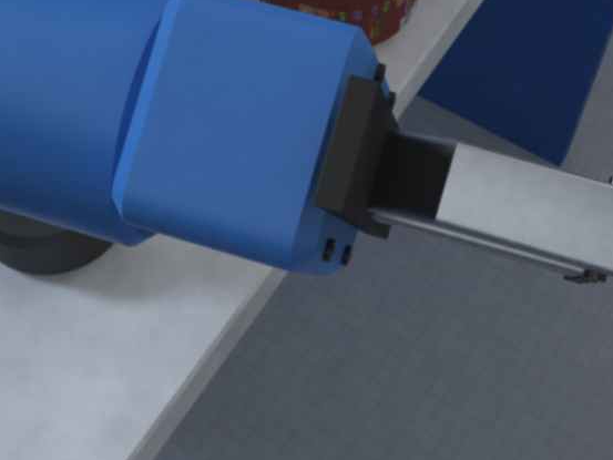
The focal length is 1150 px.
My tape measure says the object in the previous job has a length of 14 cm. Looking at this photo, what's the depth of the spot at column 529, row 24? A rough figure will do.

About 125 cm.

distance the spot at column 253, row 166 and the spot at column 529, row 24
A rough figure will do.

It's about 108 cm.

